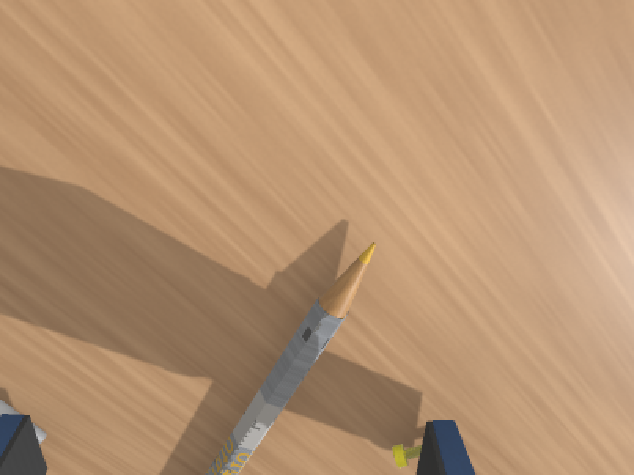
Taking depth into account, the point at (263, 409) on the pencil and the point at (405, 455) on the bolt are 4 cm apart.
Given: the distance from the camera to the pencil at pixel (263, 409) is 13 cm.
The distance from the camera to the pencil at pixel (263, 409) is 13 cm.
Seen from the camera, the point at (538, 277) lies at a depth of 12 cm.
